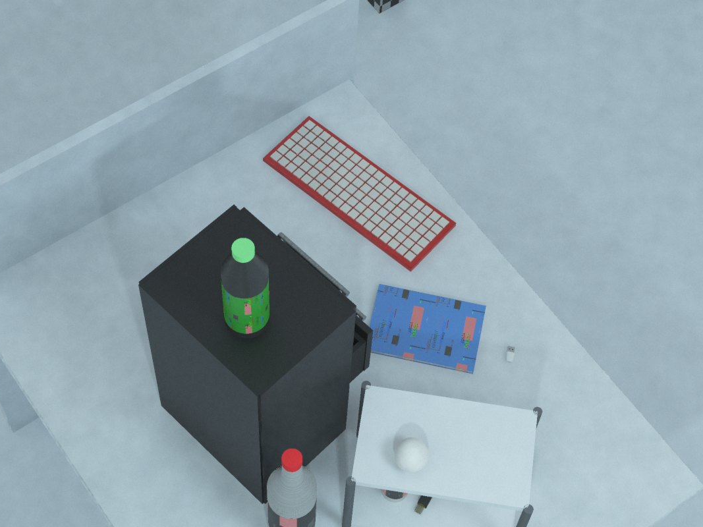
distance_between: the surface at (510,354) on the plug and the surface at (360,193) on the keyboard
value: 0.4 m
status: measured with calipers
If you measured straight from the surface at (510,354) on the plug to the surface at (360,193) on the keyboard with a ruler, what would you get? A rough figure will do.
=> 0.4 m
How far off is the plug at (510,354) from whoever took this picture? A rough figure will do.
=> approx. 2.4 m
